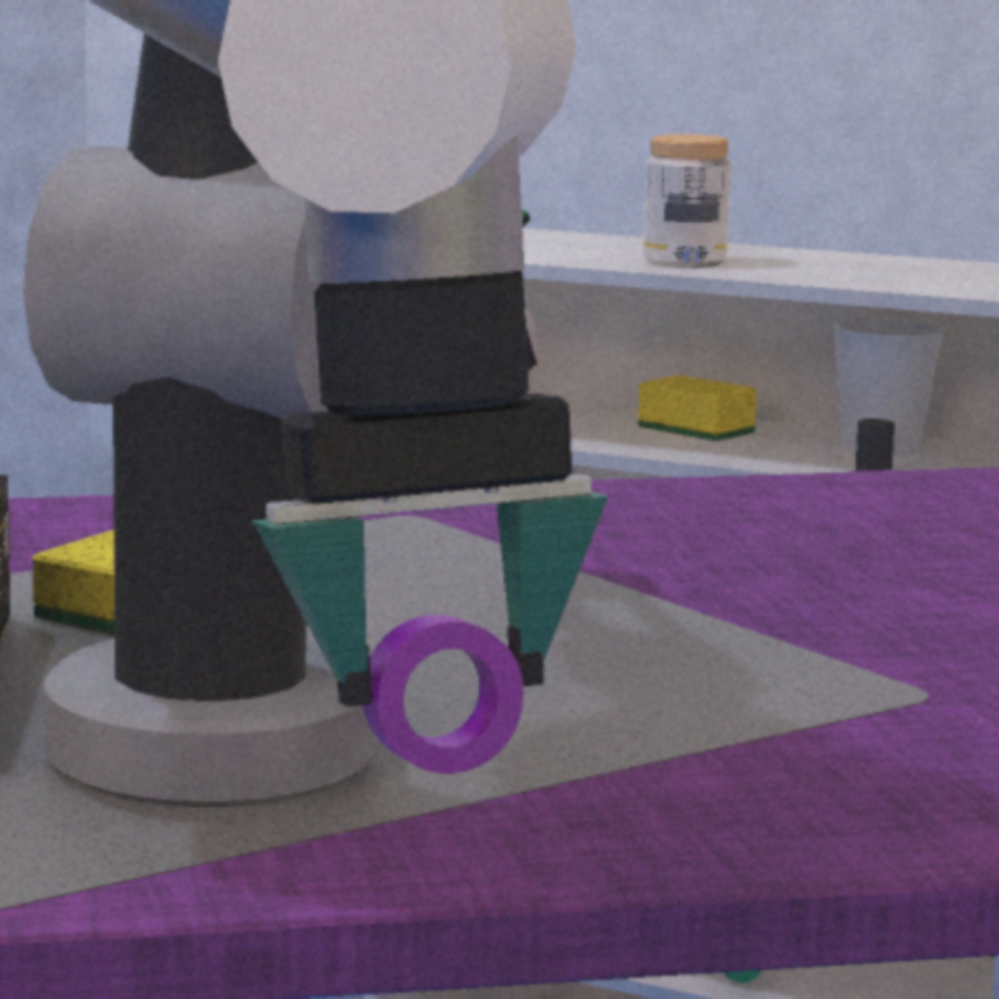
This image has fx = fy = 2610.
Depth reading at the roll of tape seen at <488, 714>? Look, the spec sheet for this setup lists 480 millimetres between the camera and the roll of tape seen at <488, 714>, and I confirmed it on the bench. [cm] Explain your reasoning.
Distance from the camera = 48.0 cm (from the question)
There's nothing to calculate: the depth is 48.0 cm.
